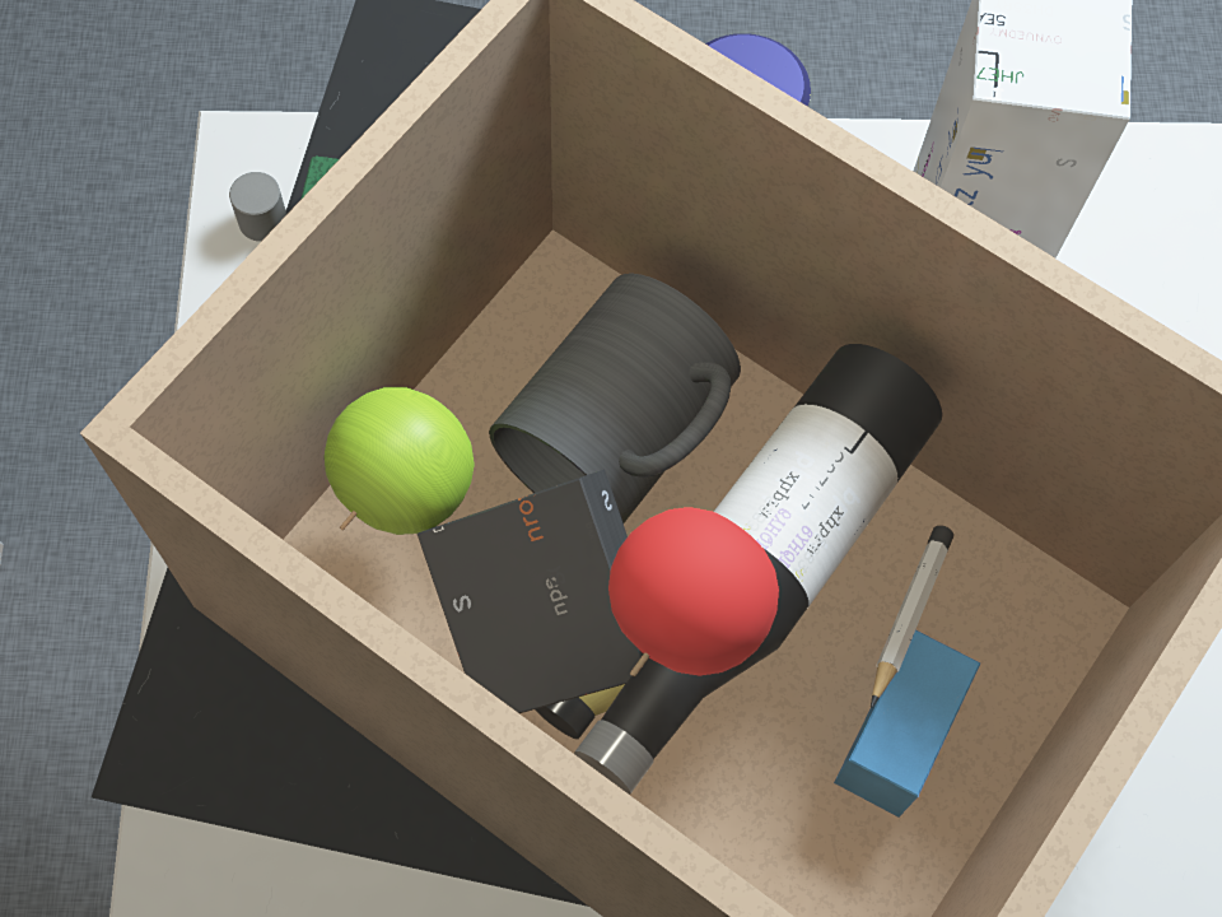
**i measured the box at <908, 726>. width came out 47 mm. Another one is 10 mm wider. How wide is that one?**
57 mm

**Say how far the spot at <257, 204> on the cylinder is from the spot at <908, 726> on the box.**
584 mm

